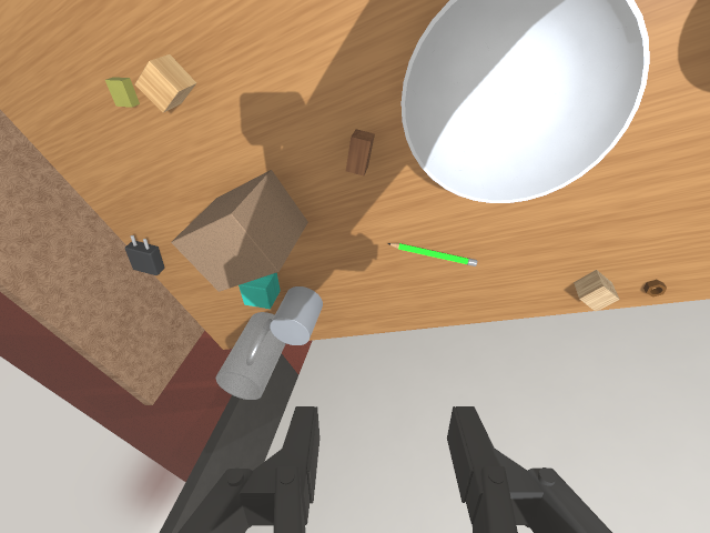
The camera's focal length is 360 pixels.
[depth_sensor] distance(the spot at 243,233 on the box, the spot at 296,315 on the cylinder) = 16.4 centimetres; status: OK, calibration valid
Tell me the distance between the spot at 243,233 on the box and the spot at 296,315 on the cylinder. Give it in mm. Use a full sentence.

A straight line from the spot at 243,233 on the box to the spot at 296,315 on the cylinder would be 164 mm long.

